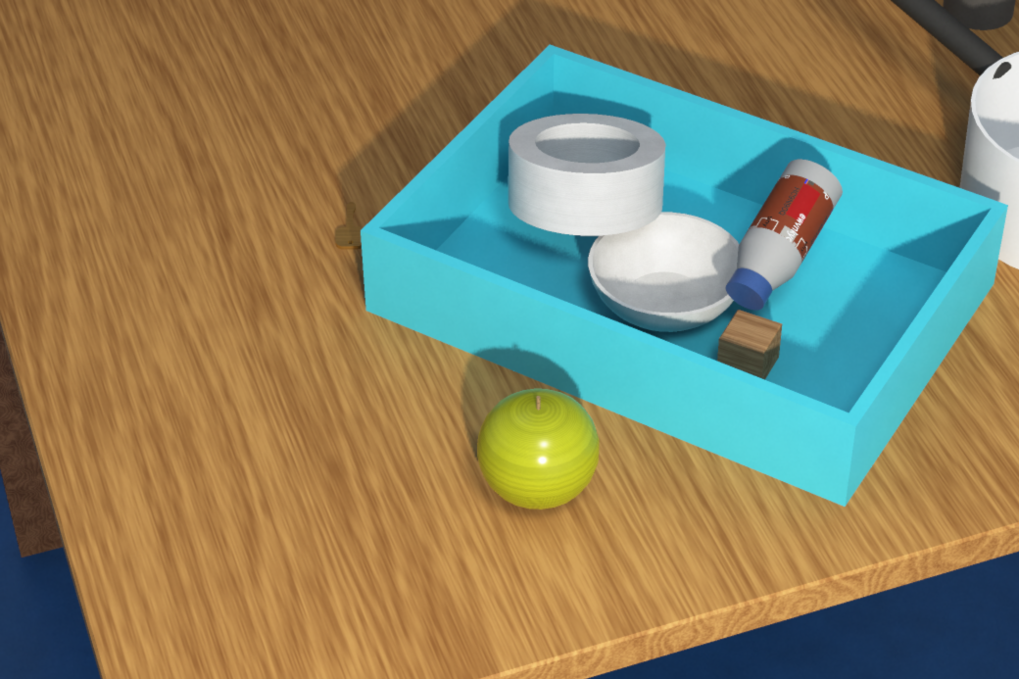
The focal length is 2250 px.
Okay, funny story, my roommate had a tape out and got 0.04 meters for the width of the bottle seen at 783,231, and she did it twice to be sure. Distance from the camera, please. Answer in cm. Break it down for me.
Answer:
True size ≈ 4.0 cm (given)
Endpoints: (755, 219), (807, 251)
Apparent size = √((807 − 755)² + (251 − 219)²) = 61 px
Depth = focal length × true size / apparent size = 2250 × 4.0 / 61 = 147.5 cm
